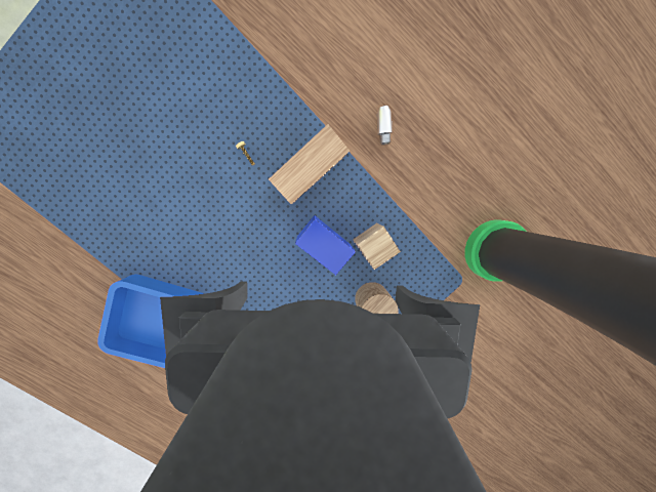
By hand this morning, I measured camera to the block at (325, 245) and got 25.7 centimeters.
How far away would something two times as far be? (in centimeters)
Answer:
51.4 centimeters.
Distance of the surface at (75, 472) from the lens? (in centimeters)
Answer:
88.3 centimeters.
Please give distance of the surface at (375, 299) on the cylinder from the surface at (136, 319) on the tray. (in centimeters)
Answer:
26.7 centimeters.
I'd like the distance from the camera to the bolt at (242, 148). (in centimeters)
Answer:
27.2 centimeters.
